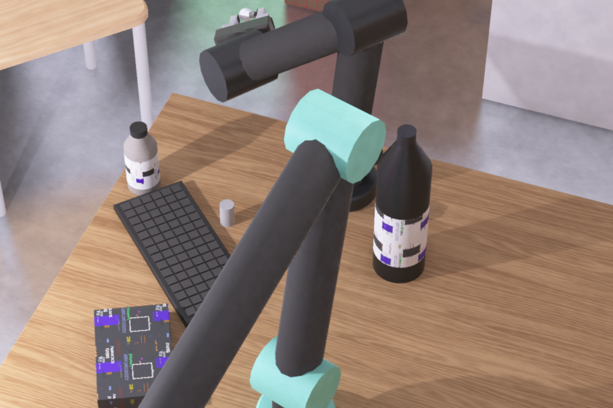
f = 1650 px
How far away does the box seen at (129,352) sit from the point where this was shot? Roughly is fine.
Estimated at 2.6 m.
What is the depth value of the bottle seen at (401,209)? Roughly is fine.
I'd estimate 2.6 m.
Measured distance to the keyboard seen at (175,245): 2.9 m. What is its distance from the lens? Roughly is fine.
According to the information above, 2.9 m.
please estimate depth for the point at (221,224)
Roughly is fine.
It's 3 m away.
